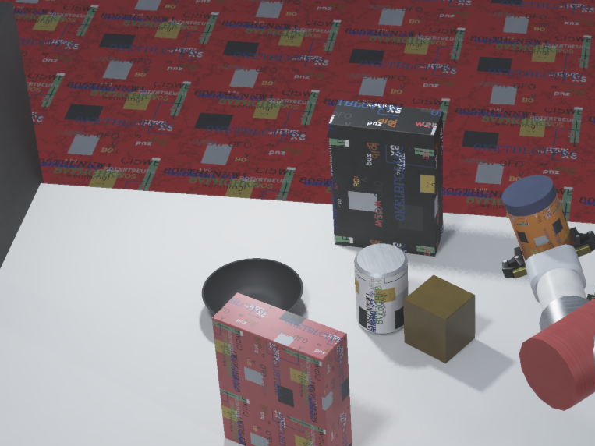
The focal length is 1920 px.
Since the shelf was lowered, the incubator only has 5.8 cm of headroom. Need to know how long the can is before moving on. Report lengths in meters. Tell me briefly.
Estimated 0.13 metres.
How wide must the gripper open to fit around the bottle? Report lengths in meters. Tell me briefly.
Around 0.07 metres across.
